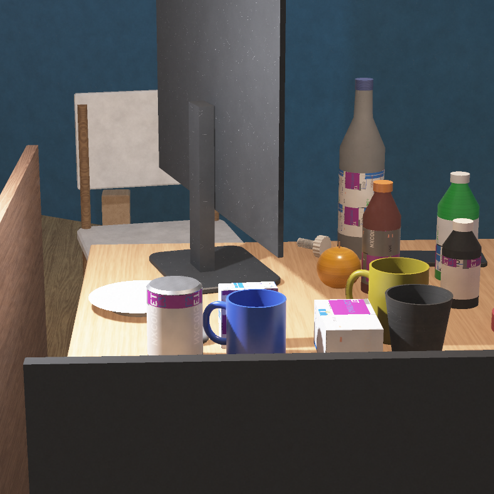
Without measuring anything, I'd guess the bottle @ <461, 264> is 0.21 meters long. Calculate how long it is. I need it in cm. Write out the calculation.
Depth ≈ 187.3 cm
Endpoints: (458, 308), (463, 218)
Apparent size = sqrt((463 - 458)^2 + (308 - 218)^2) = 90 px
Focal length ≈ 1260 px
Real size = depth * apparent size / focal length = 187.3 * 90 / 1260 = 13.4 cm
